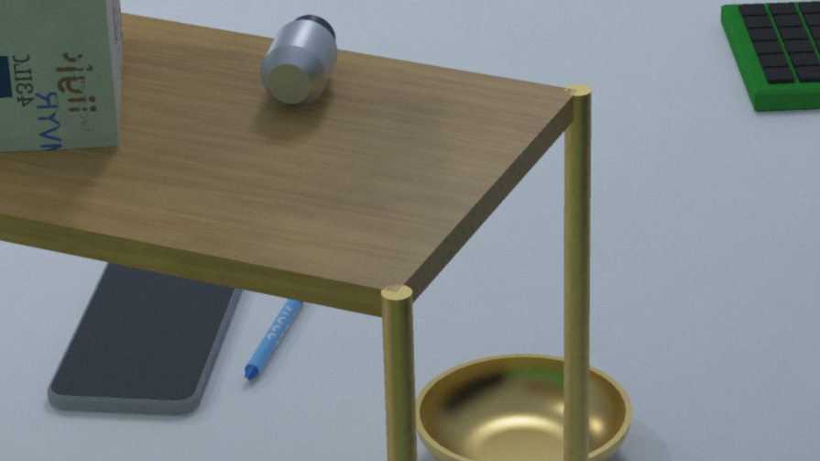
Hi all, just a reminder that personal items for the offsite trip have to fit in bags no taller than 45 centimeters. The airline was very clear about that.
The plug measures 2.4 centimeters across.
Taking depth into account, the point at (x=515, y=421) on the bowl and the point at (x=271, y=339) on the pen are 14.2 centimeters apart.
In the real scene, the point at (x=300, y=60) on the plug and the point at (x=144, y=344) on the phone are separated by 40.9 centimeters, point to point.
